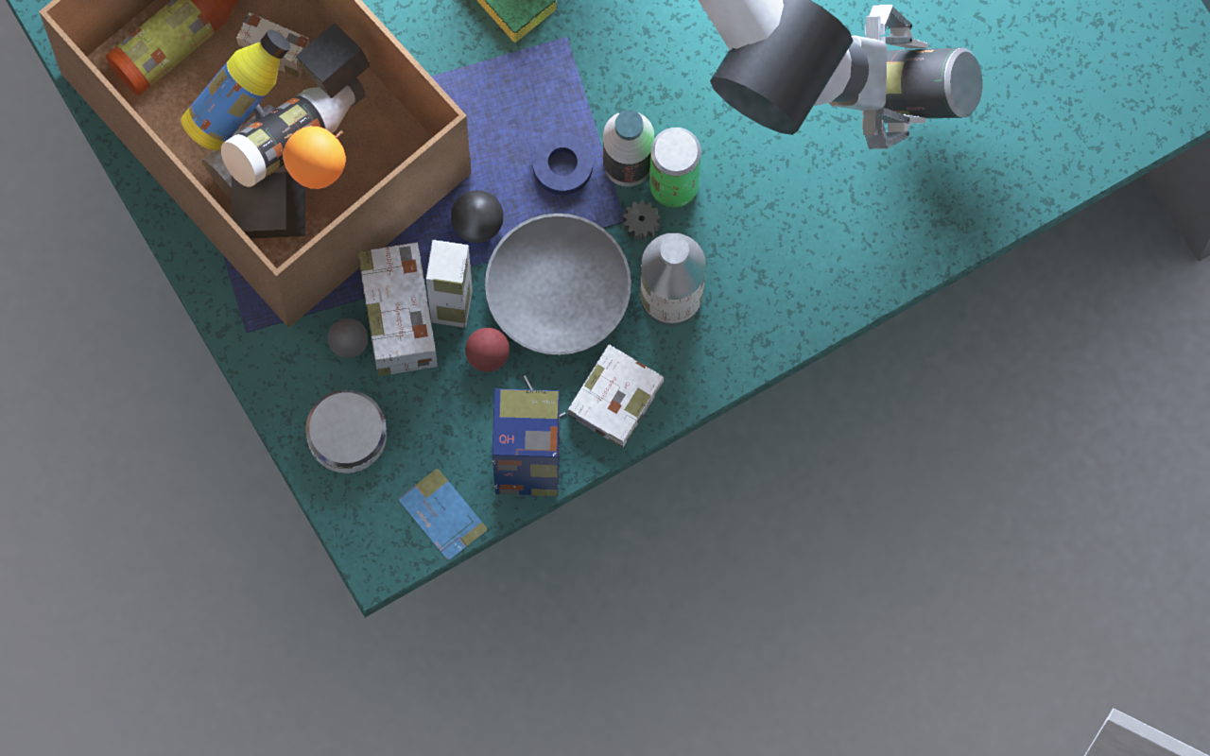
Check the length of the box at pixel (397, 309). 0.4 ft
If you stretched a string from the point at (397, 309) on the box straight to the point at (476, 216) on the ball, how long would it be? 0.4 ft
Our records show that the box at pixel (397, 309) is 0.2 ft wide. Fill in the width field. 0.2 ft
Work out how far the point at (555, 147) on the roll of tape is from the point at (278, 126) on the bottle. 1 ft
